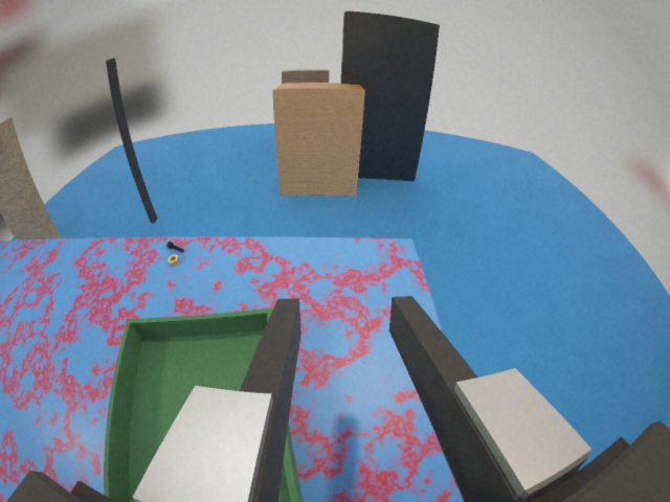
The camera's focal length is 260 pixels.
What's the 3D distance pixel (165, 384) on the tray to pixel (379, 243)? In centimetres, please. 27.3 centimeters
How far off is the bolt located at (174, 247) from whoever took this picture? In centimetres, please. 28.7 centimeters
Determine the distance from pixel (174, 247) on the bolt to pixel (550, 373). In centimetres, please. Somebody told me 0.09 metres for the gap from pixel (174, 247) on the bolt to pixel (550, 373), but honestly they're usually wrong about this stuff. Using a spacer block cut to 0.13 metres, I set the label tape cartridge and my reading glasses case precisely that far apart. 172.4 centimeters
